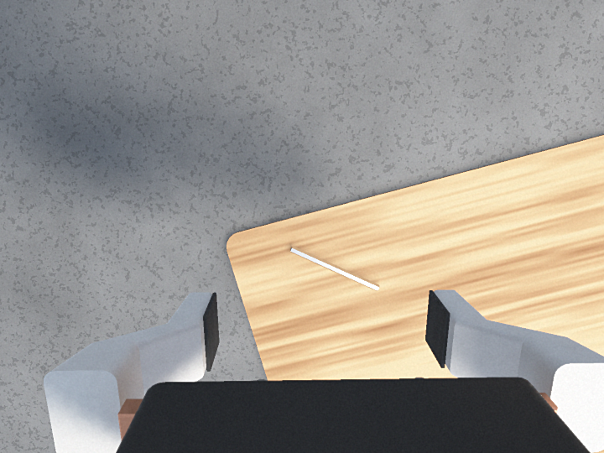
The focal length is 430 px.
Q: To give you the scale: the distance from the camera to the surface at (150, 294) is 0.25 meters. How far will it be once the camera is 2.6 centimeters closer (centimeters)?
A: 22.4 centimeters.
